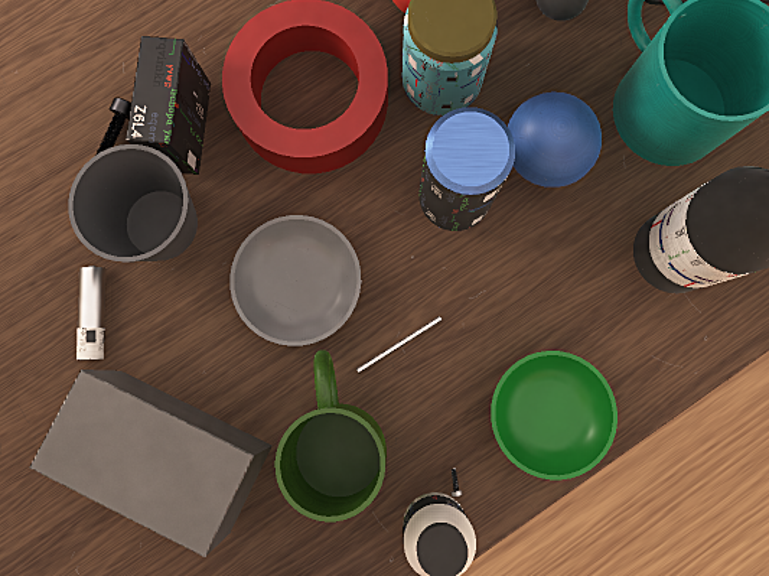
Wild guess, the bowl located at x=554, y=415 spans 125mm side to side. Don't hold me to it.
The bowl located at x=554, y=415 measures 85mm across.
